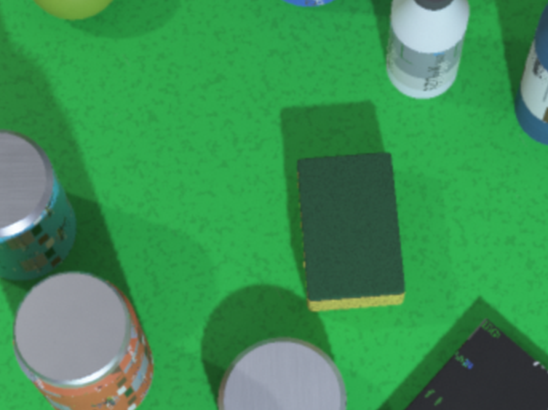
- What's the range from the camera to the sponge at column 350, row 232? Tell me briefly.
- Somewhere near 42.7 inches.
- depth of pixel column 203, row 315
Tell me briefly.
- It's 43.4 inches away.
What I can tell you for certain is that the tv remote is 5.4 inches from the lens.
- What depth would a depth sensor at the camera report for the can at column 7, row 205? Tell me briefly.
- Estimated at 40 inches.
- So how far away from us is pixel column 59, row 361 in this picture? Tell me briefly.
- Pixel column 59, row 361 sits about 38.1 inches away.
